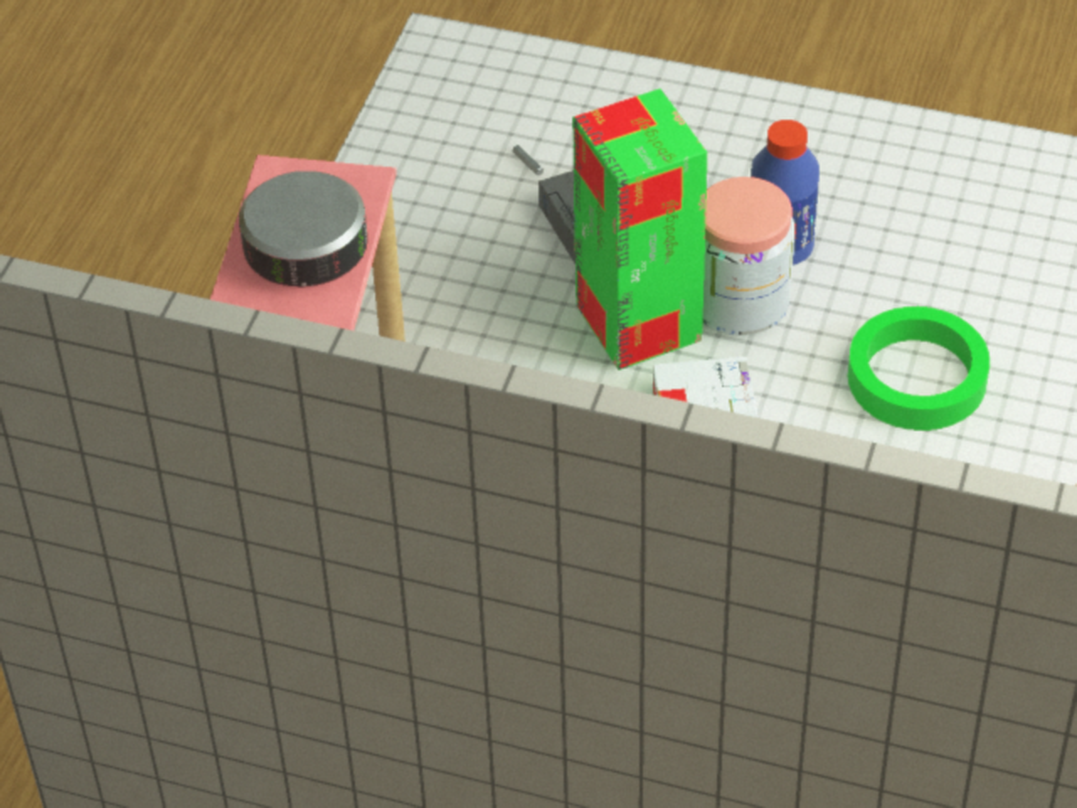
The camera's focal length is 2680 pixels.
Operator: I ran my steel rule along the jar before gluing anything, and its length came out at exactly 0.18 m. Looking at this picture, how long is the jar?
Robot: The span of the jar along its longest direction is 0.18 m.
